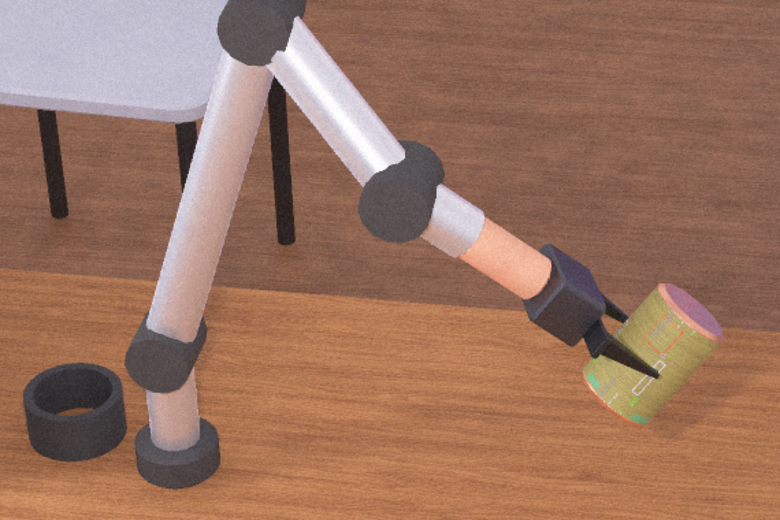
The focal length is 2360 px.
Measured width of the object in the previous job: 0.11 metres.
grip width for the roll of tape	0.09 metres
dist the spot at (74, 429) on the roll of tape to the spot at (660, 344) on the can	0.58 metres
